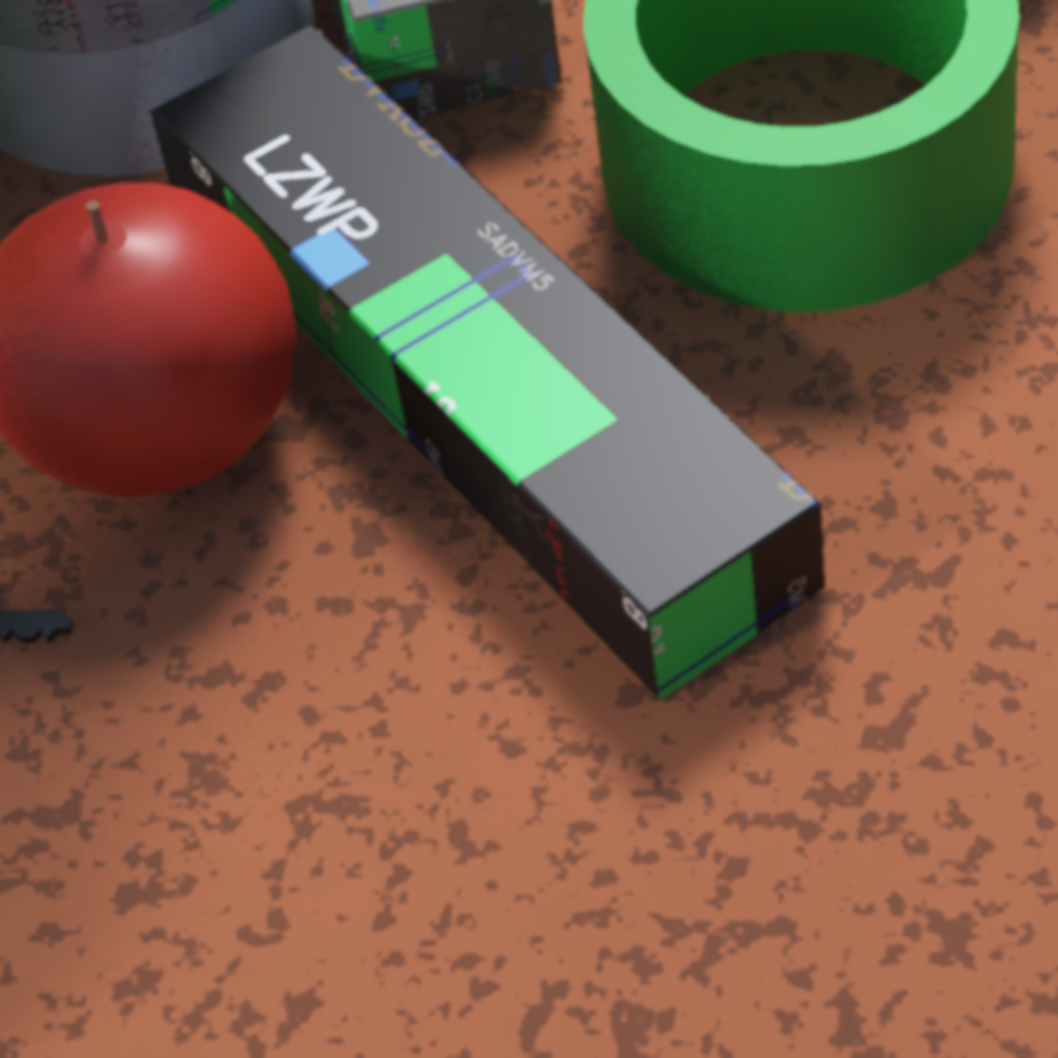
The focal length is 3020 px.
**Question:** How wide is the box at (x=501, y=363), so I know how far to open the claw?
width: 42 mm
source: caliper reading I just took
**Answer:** 42 mm

